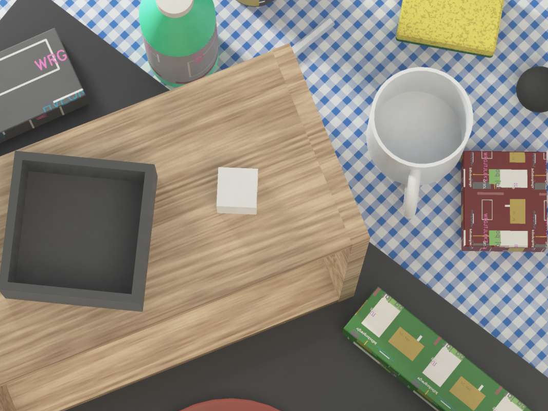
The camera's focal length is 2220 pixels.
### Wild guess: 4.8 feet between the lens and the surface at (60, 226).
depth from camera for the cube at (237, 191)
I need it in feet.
5.1 feet

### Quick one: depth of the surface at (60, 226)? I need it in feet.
5.2 feet

